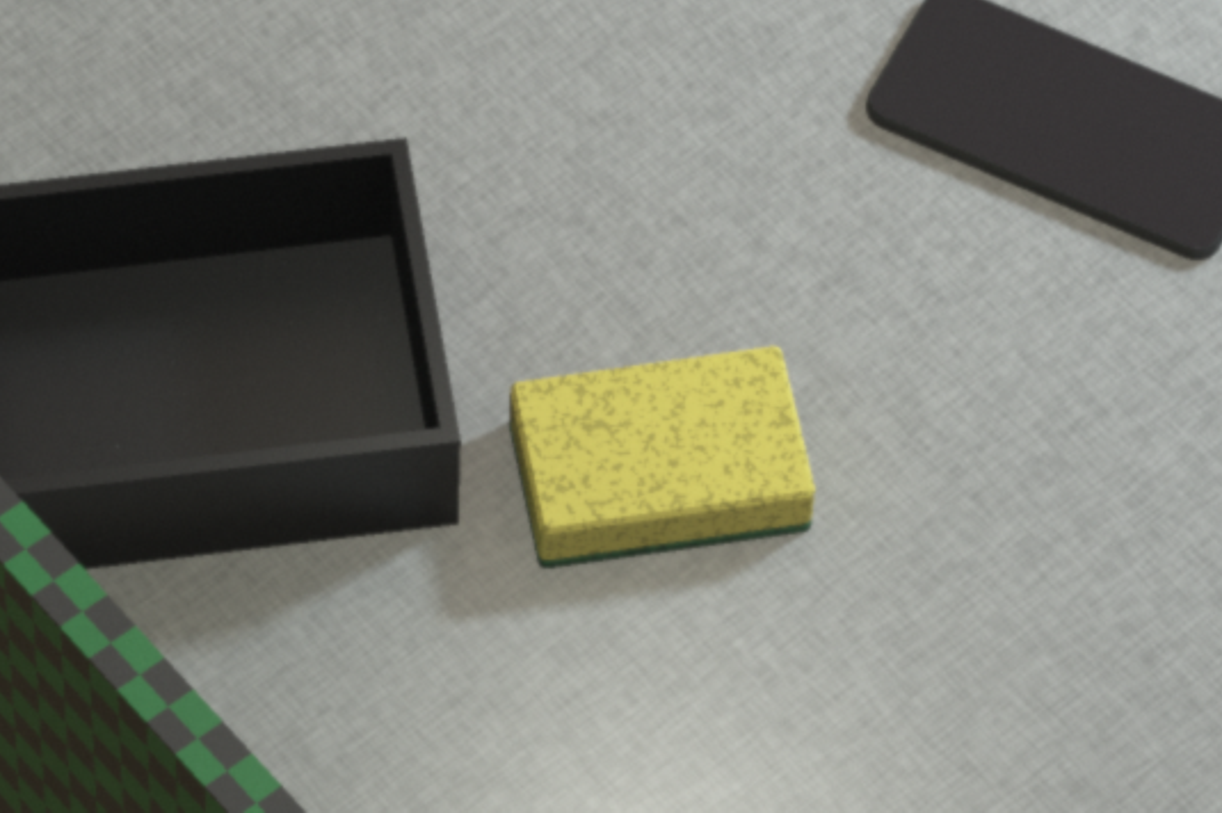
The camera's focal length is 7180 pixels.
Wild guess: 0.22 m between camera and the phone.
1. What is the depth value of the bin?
2.86 m
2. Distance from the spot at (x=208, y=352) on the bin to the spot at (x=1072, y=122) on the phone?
0.37 m
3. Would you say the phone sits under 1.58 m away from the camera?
no
